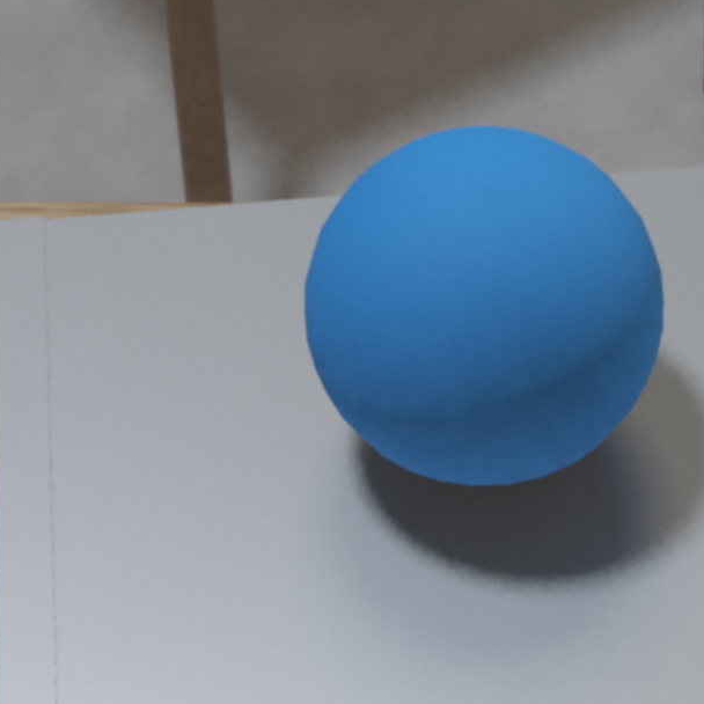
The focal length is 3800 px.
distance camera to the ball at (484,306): 671 millimetres
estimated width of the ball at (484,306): 65 millimetres
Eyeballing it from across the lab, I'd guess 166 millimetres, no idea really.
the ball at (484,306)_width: 65 millimetres
